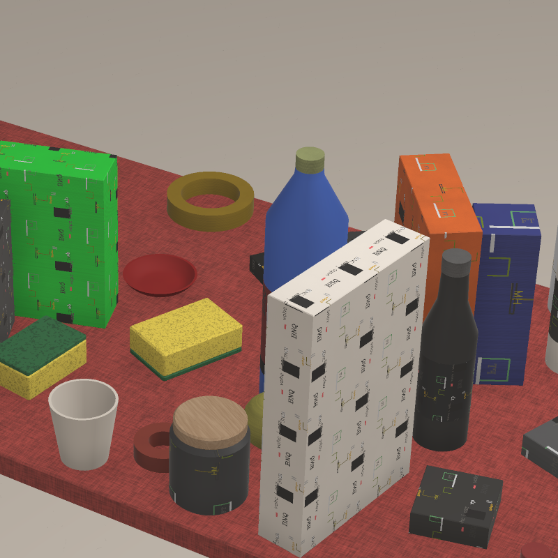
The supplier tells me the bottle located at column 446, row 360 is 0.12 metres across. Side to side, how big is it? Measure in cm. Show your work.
Physical span = 12.0 cm (from the question)
Answer: 12.0 cm
